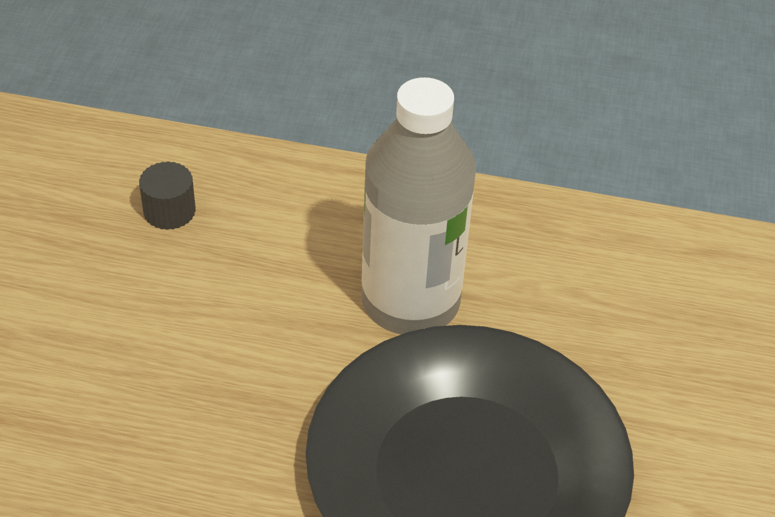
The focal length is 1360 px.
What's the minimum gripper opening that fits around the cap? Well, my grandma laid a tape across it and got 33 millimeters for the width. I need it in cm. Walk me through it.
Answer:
Actual size: about 3.3 cm, as given
So the width is 3.3 cm.
